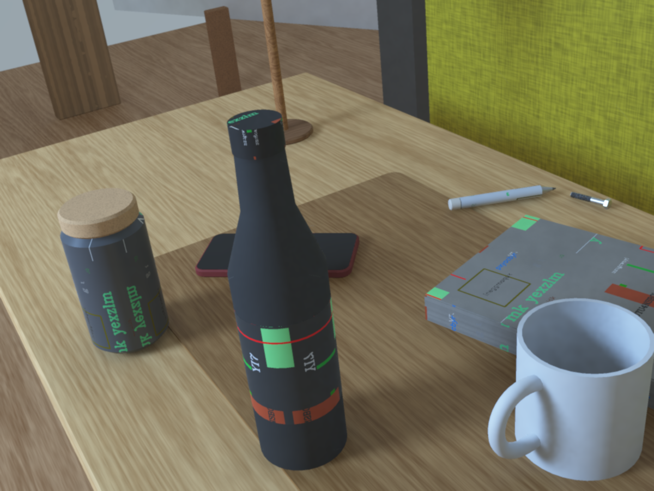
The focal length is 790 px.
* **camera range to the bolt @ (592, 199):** 0.79m.
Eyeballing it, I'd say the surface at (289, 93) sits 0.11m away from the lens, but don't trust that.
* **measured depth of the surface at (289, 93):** 1.19m.
